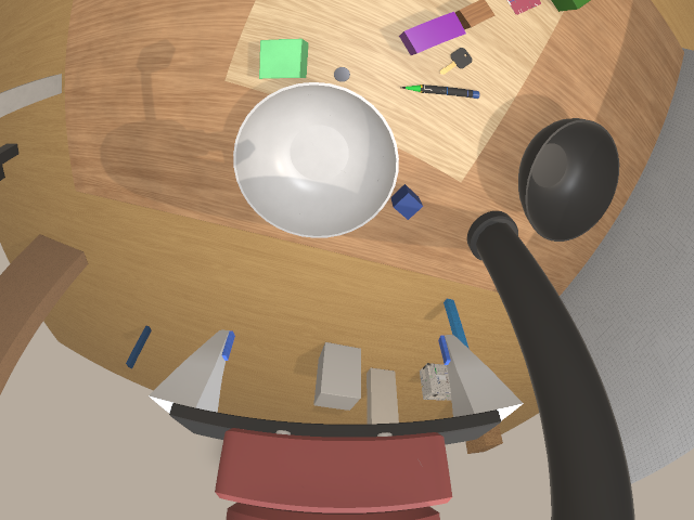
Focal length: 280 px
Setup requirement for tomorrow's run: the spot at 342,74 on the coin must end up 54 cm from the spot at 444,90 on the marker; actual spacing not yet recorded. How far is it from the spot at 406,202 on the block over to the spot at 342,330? 172.1 cm.
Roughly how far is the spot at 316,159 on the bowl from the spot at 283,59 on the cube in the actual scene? 14.4 cm.
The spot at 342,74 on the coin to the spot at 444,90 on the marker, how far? 12.6 cm.
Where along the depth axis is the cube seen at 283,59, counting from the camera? 23.6 cm.
